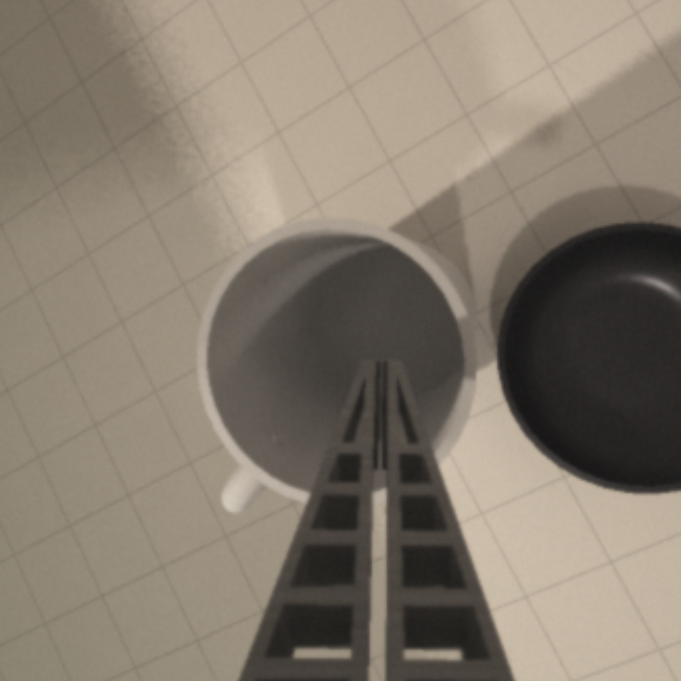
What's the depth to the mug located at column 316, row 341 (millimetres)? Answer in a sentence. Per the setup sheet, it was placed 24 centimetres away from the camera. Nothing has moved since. The depth at the mug located at column 316, row 341 is 240 millimeters.
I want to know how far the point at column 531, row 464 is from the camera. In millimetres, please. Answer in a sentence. In camera coordinates, the point at column 531, row 464 has a depth of 234 millimeters.
